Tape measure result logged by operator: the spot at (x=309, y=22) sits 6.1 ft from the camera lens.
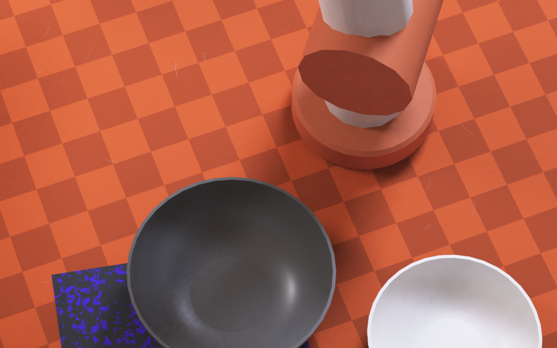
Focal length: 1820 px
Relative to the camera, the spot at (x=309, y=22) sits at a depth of 6.1 ft.
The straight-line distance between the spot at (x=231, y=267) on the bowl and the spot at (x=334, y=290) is 0.3 ft.
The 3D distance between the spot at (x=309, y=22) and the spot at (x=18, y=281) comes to 1.3 ft.
